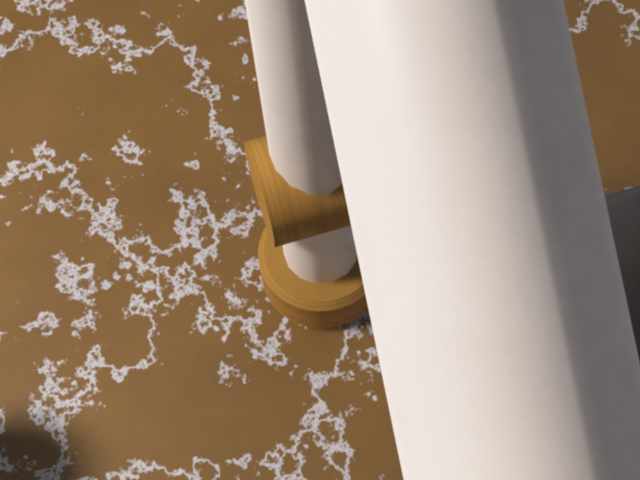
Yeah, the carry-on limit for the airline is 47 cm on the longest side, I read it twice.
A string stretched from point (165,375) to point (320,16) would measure 54 cm.
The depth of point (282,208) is 62 cm.
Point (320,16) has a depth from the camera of 21 cm.
